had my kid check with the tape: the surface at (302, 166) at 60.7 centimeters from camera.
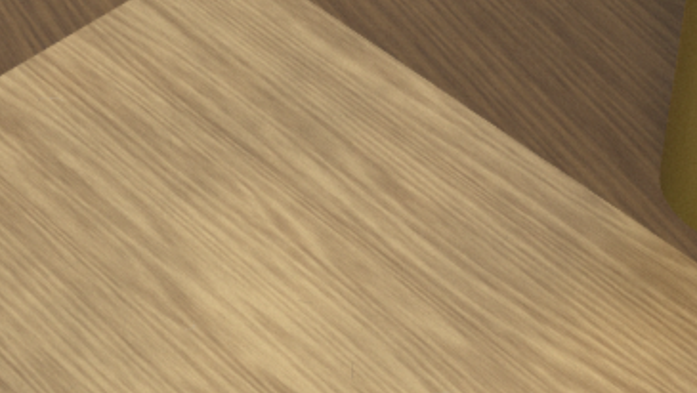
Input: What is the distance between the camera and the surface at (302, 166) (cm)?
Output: 60.7 centimeters.
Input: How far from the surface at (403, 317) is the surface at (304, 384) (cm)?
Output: Approx. 5.4 centimeters.
